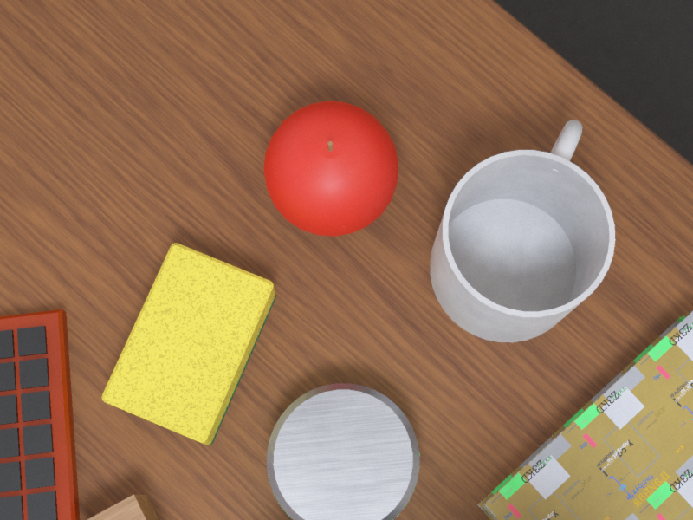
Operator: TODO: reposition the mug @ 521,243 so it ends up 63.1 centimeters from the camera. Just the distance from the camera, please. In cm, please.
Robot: 65.5 centimeters
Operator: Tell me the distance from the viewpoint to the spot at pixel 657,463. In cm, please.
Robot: 59.8 centimeters
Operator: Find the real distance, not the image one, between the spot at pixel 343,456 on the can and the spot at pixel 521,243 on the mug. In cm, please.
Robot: 17.1 centimeters
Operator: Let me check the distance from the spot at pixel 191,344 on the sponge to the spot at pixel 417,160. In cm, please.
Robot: 18.1 centimeters
